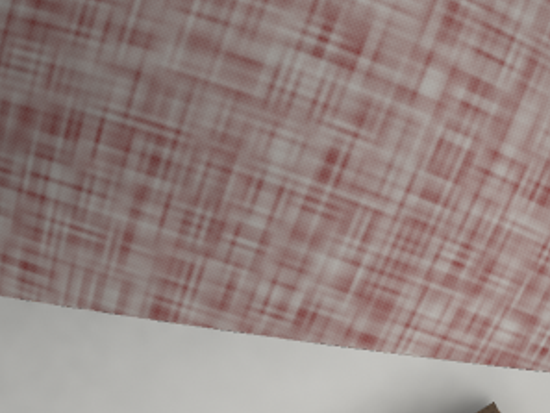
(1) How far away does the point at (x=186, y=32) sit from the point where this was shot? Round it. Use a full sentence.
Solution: The range from the camera to the point at (x=186, y=32) is 6 inches.
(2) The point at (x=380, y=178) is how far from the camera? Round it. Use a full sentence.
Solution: The point at (x=380, y=178) sits 7 inches from the camera.
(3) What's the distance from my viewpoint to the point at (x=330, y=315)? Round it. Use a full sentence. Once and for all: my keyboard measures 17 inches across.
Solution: Seen from the camera, the point at (x=330, y=315) lies at a depth of 7 inches.
